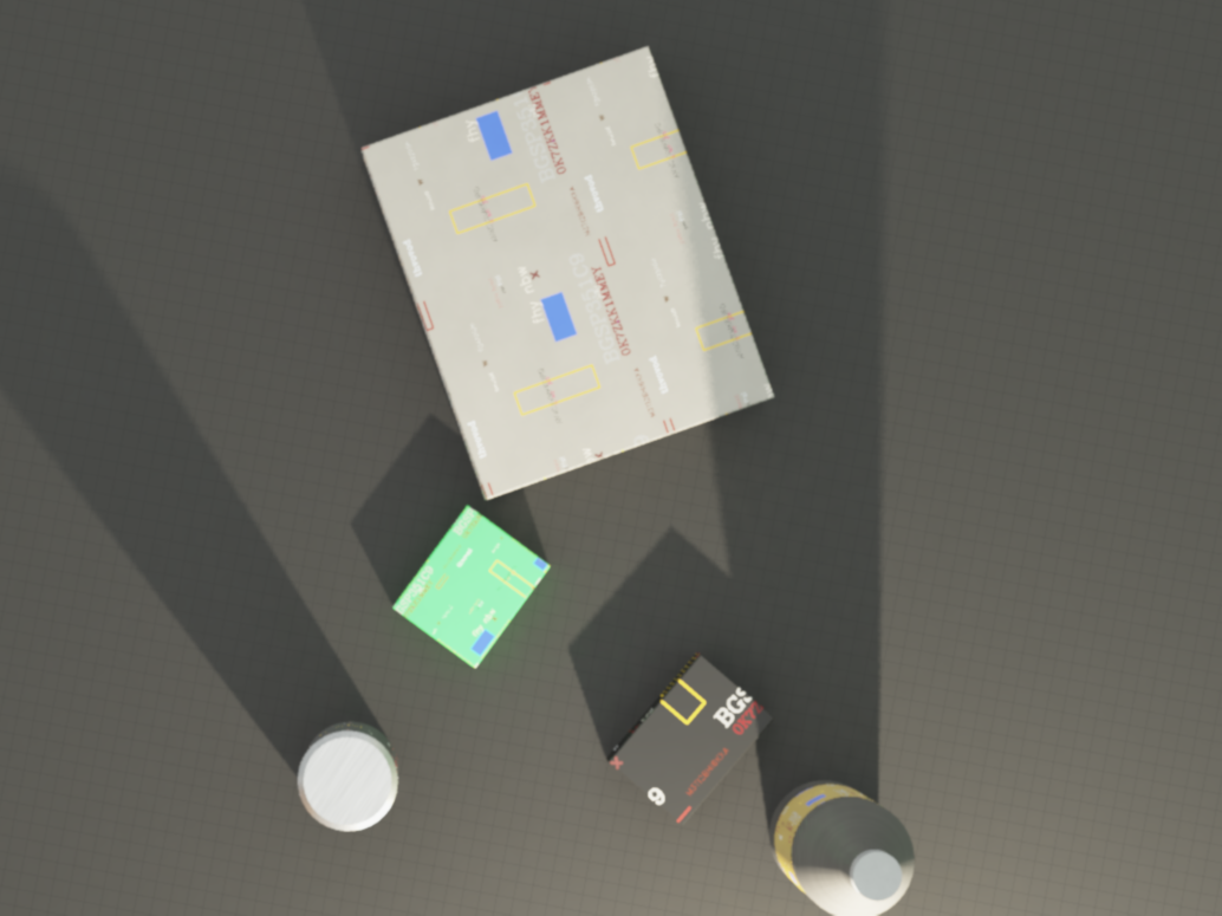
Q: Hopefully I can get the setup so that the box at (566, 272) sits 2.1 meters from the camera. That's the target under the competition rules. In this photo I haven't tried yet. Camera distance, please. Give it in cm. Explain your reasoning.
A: Actual span ≈ 20.7 cm
Opposite edges: (423, 323), (711, 221)
Span in pixels = √((711 − 423)² + (323 − 221)²) = 306 px
Focal length ≈ 3720 px
Depth = focal length × actual span / span in pixels = 3720 × 20.7 / 306 = 251.6 cm
